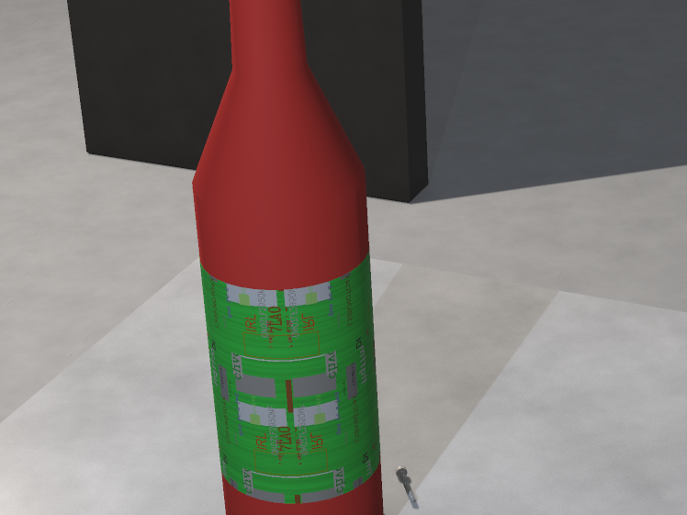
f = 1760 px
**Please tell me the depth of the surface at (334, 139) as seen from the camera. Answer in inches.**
29.5

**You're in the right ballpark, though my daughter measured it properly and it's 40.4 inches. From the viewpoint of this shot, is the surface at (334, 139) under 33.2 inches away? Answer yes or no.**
No.

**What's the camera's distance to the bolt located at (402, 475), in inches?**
47.6

